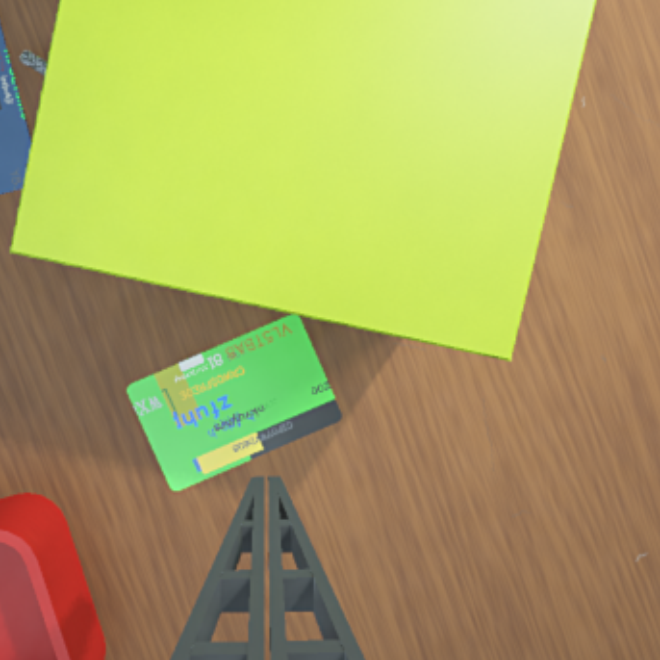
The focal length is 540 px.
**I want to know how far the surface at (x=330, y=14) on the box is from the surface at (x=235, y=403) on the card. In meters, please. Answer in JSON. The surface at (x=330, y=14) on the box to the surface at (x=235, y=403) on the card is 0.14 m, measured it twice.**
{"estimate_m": 0.14}

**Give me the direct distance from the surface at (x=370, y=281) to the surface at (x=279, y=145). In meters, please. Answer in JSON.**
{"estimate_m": 0.038}

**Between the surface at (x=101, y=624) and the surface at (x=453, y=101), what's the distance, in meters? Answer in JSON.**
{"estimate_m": 0.225}

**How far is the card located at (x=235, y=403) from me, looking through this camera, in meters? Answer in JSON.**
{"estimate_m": 0.207}

